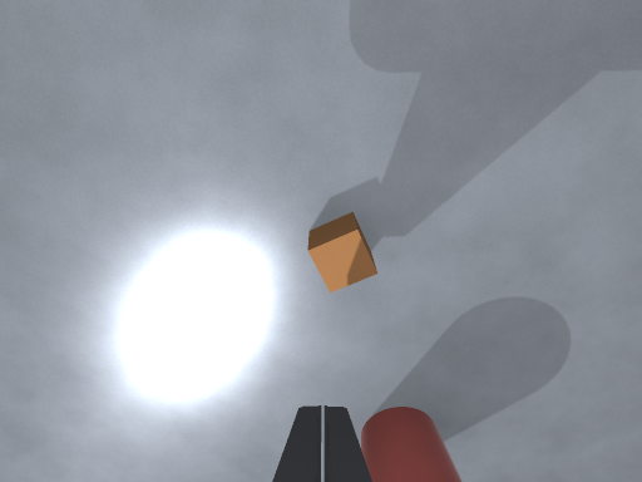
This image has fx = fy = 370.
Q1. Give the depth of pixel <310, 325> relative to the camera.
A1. 20.3 cm

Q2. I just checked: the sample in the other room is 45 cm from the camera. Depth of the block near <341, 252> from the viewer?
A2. 16.1 cm

